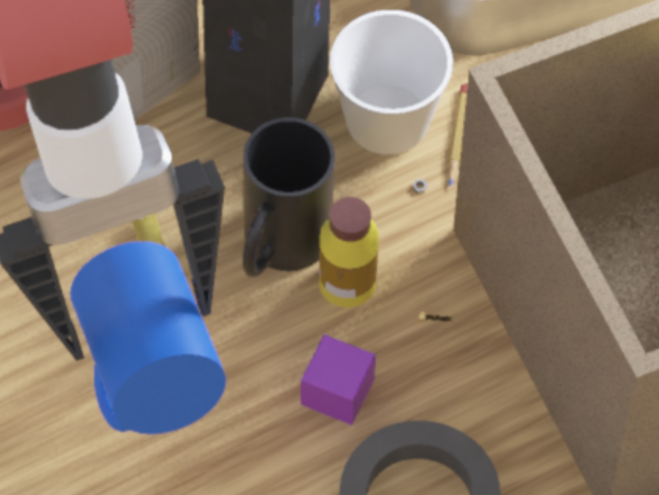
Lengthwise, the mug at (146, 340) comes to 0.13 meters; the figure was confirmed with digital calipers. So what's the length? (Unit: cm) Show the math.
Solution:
Actual span: about 13.0 cm (from the question)
No estimate is needed, so the answer is 13.0 cm.
